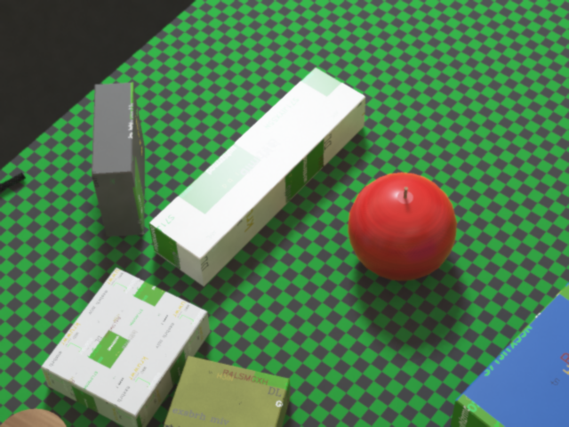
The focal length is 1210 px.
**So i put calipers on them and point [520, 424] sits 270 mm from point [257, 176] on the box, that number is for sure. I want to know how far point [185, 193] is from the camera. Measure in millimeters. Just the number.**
860

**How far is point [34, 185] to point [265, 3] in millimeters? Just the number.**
255

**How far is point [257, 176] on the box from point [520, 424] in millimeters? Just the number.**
270

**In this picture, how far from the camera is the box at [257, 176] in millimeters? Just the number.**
867

